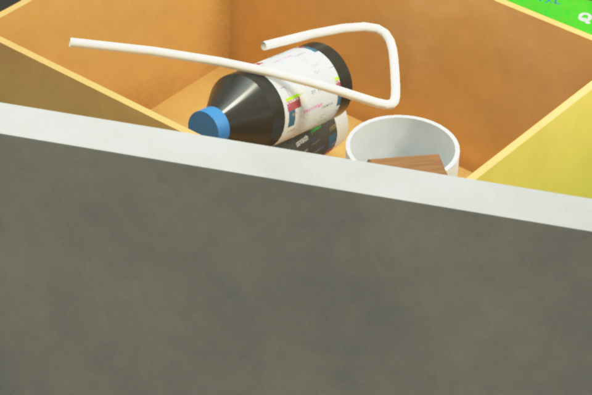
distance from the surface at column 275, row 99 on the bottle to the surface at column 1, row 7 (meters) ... 1.597
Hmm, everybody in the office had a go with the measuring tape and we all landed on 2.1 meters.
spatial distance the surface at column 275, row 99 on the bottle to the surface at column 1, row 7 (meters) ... 2.1
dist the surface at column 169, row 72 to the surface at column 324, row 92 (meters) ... 0.285
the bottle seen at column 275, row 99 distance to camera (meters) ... 1.972
